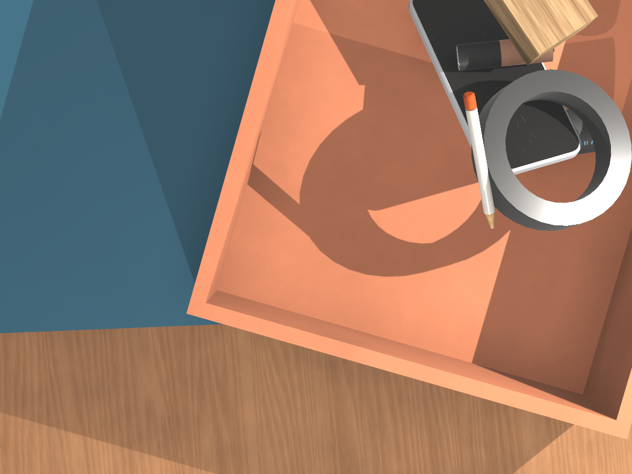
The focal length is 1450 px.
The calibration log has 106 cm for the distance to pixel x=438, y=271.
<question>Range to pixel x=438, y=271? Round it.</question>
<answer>106 cm</answer>
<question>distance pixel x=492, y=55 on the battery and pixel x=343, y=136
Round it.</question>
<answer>13 cm</answer>
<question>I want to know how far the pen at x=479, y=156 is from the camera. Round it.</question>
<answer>94 cm</answer>
